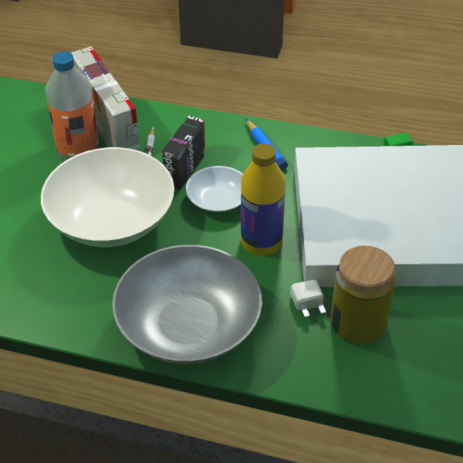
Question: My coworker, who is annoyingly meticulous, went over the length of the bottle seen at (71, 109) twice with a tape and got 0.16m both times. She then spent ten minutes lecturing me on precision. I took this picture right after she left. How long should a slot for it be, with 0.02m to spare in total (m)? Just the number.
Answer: 0.18

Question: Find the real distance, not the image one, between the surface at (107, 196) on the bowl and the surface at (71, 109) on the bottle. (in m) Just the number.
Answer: 0.14

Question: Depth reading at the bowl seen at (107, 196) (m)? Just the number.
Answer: 1.36

